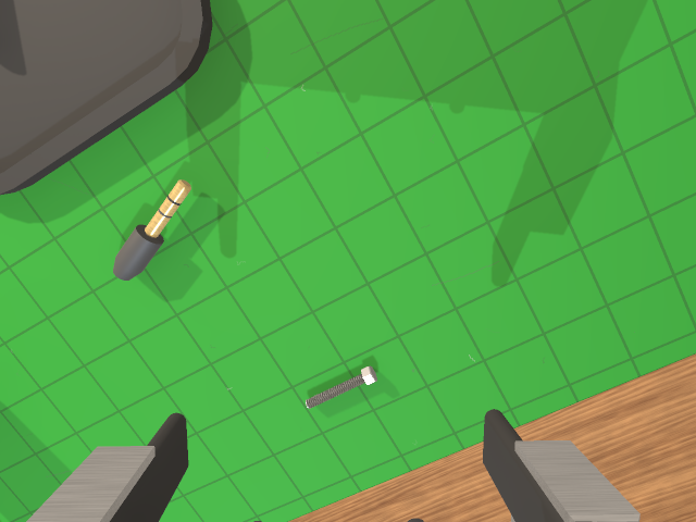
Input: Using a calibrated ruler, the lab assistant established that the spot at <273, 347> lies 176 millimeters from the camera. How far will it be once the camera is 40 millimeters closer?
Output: 136 millimeters
